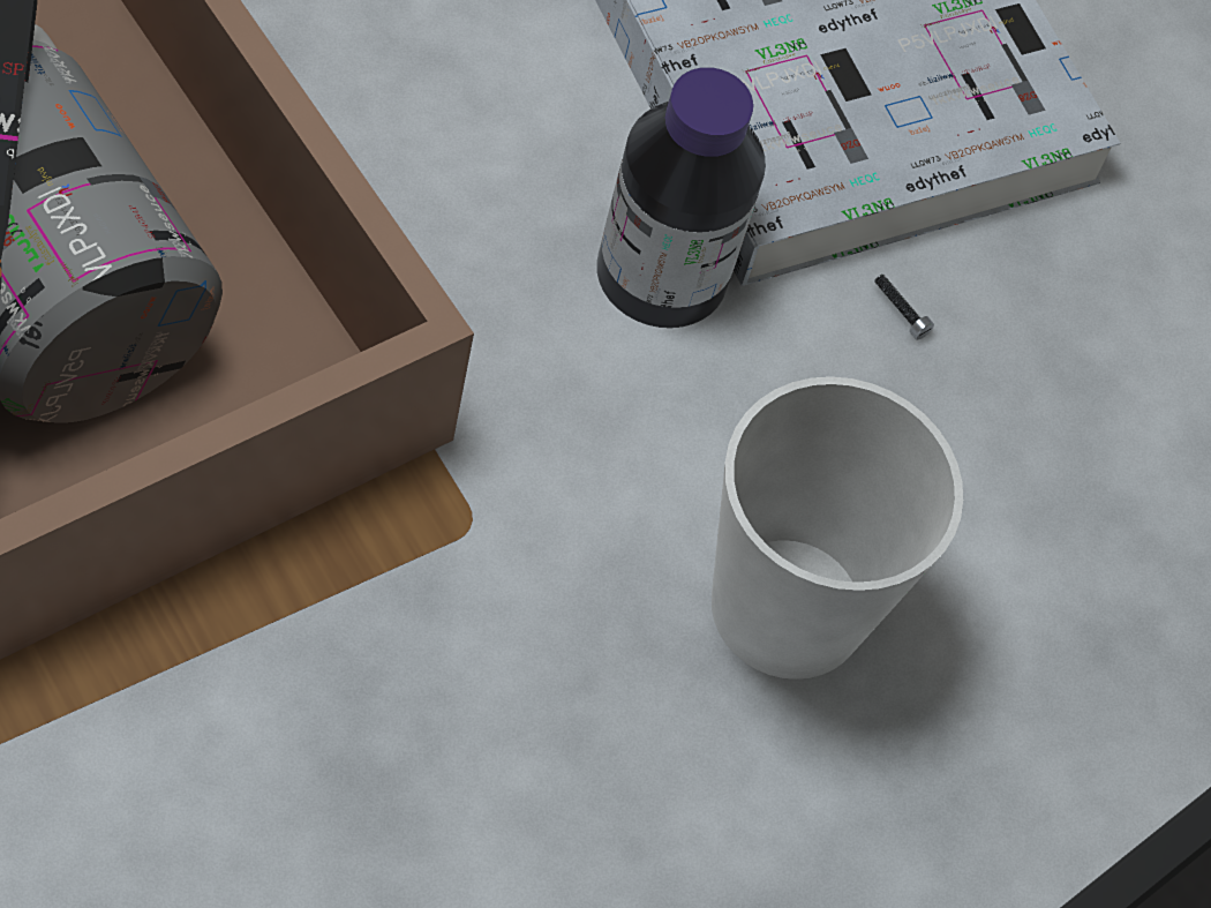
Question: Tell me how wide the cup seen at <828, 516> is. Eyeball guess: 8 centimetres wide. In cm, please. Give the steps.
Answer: Distance from the camera: about 98.3 cm
Endpoints: (716, 625), (913, 406)
Size in pixels = sqrt((913 - 716)^2 + (625 - 406)^2) = 295 px
Focal length: about 2790 px
Actual size = distance from the camera * size in pixels / focal length = 98.3 * 295 / 2790 = 10.4 cm
